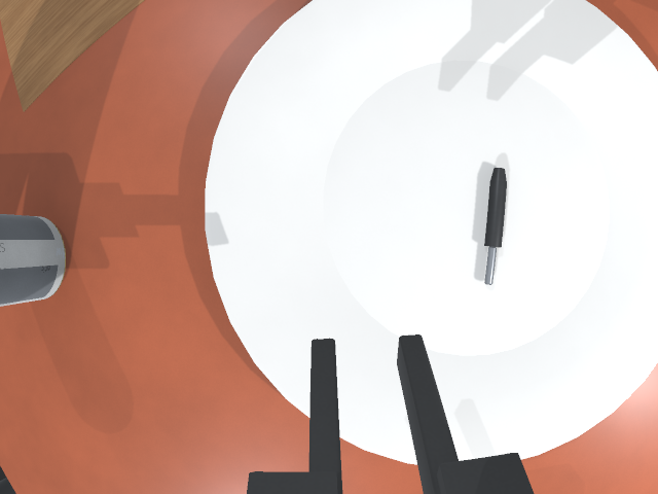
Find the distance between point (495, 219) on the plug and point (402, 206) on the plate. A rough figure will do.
Close to 4cm.
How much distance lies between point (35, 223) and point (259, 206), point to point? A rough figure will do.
14cm or so.
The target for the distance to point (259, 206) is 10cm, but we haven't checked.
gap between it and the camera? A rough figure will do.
I'd estimate 20cm.
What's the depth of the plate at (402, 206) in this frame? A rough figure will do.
Its depth is about 20cm.
